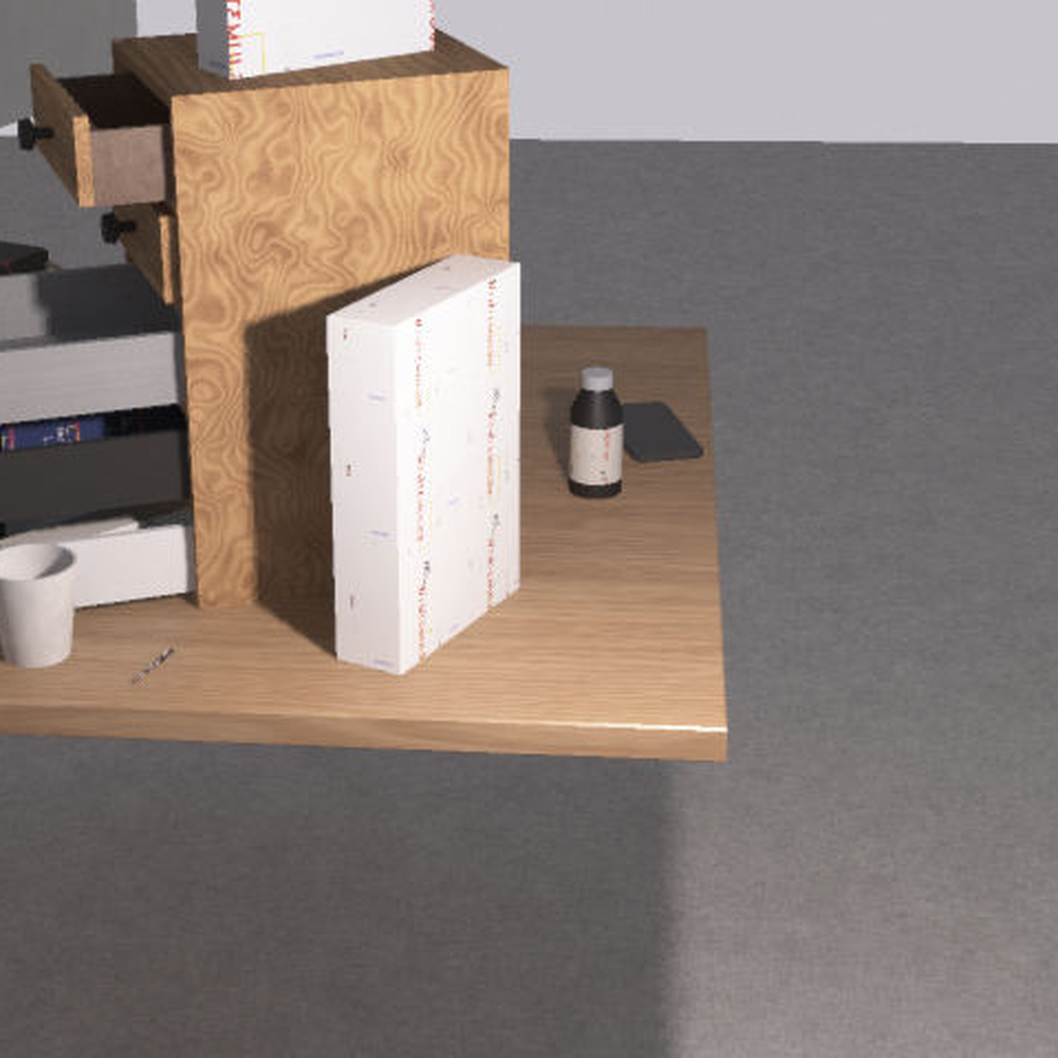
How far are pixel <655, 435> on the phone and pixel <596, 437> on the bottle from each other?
0.6ft
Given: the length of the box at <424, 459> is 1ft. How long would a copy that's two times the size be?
That comes to 2ft.
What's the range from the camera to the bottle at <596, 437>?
6.8ft.
